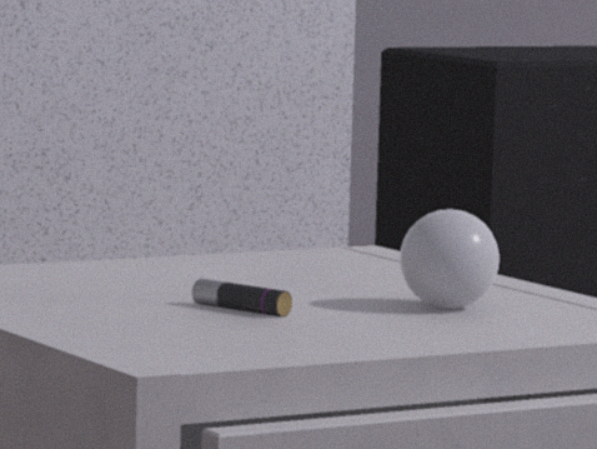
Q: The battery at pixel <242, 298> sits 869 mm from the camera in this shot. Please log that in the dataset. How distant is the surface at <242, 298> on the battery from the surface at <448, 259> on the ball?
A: 65 mm
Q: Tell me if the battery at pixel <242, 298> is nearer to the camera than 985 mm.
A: yes
